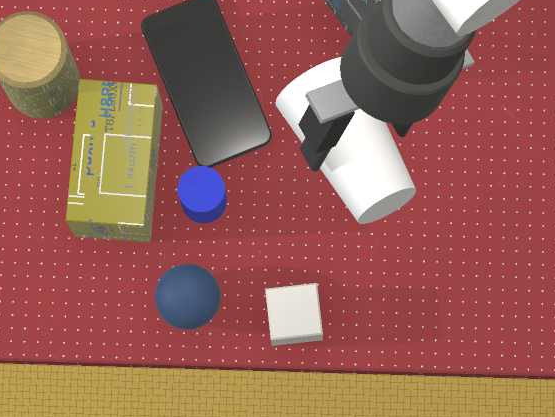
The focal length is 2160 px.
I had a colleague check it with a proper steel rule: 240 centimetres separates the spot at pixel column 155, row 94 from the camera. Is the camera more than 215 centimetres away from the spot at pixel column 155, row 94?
Yes
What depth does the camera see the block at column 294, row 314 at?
The camera is 240 centimetres from the block at column 294, row 314.
